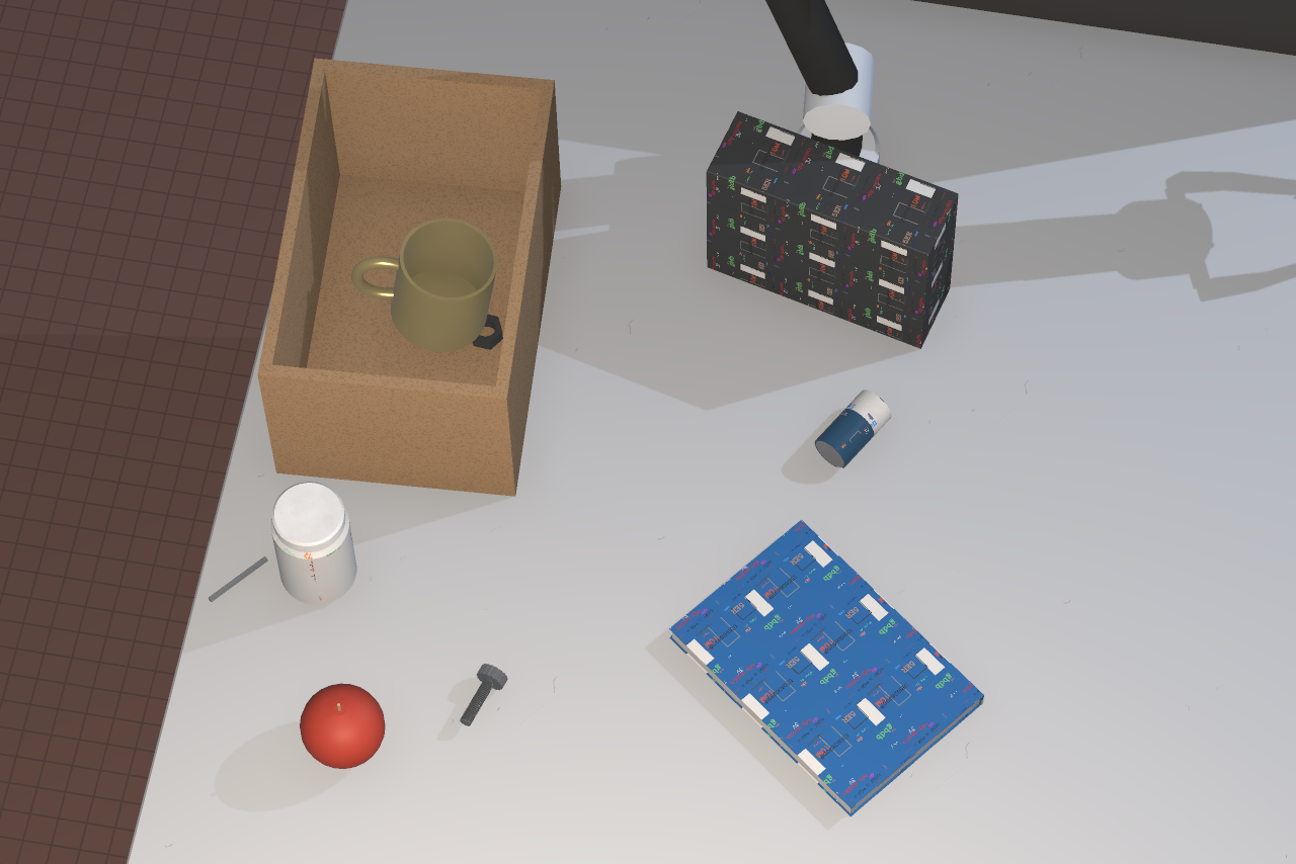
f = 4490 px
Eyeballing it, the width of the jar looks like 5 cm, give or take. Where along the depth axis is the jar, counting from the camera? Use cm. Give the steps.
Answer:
Physical size ≈ 6.1 cm
Opposite edges: (275, 549), (351, 536)
Apparent size = √((351 - 275)² + (549 - 536)²) = 77 px
Distance = focal length × physical size / apparent size = 4490 × 6.1 / 77 = 355.7 cm
